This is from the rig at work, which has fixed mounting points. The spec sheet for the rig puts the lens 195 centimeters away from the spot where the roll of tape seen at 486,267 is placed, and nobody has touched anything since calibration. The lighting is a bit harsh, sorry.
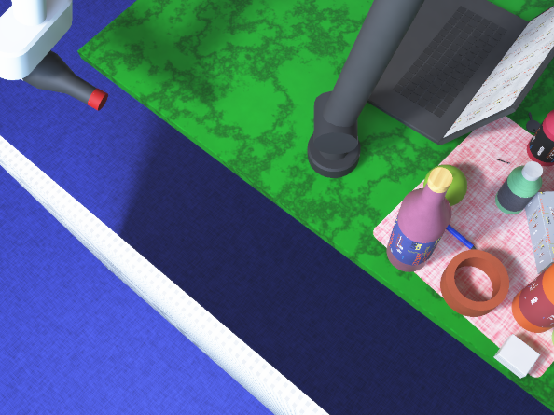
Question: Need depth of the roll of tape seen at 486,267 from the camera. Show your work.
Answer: Depth: about 195.0 cm, as given
No estimate is needed, so the answer is 195.0 cm.
